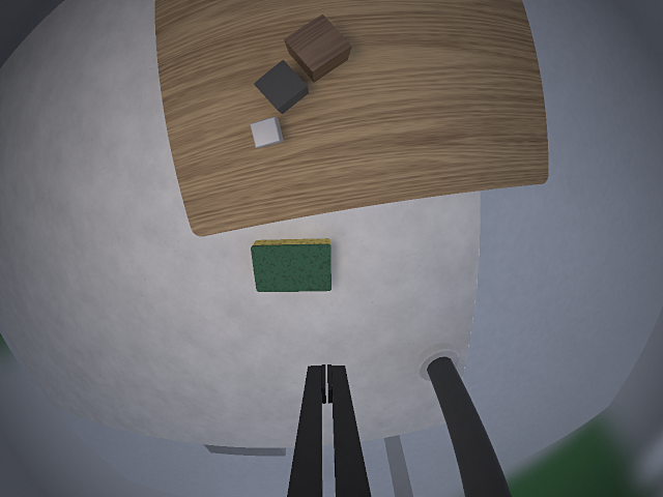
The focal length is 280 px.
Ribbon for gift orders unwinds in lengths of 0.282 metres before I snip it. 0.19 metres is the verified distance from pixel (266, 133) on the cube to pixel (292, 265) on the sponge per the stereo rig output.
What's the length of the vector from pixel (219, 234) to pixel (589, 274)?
2.47 metres
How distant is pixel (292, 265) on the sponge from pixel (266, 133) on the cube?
0.19 metres
